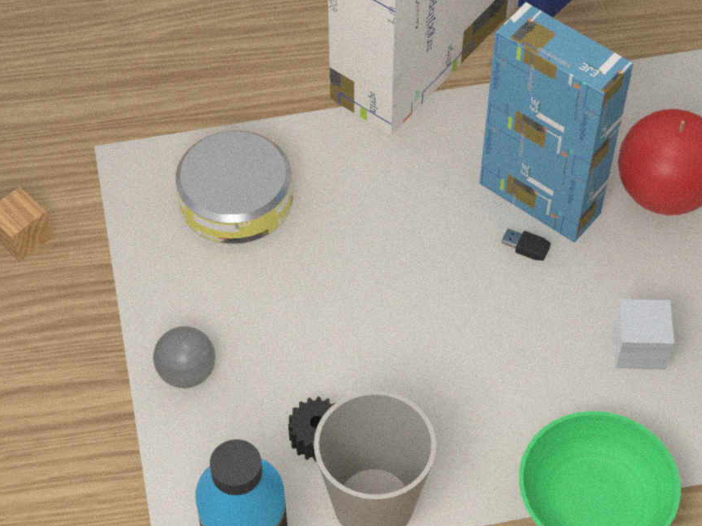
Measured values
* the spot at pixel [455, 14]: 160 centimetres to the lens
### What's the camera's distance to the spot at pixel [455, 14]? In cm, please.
160 centimetres

